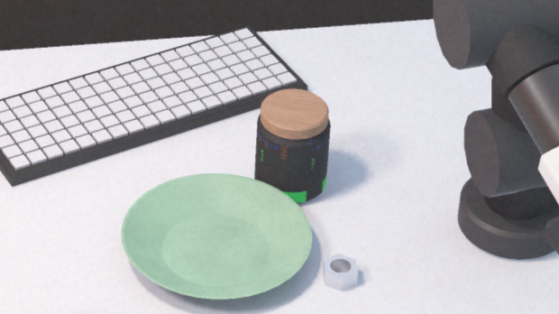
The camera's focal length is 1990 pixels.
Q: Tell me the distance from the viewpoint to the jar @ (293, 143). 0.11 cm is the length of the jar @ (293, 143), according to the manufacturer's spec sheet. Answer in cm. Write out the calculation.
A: 0.11 cm can't be right, so I'll go by the picture.
Real size ~ 11.0 cm
Opposite edges: (288, 196), (296, 89)
Size in the image = sqrt((296 - 288)**2 + (196 - 89)**2) = 107 px
Depth = focal length * real size / size in the image = 1990 * 11.0 / 107 = 204.6 cm
